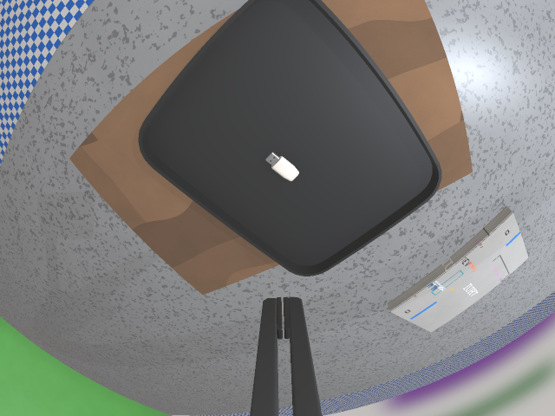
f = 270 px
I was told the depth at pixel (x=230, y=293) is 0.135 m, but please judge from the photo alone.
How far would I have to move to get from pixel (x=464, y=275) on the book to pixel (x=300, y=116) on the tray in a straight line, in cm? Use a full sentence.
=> The vector from pixel (x=464, y=275) on the book to pixel (x=300, y=116) on the tray has a length of 27.2 cm.
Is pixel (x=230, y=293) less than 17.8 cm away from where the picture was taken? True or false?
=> False.
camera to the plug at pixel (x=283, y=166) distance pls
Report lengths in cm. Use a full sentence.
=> The scene depth at the plug at pixel (x=283, y=166) is 19.1 cm.
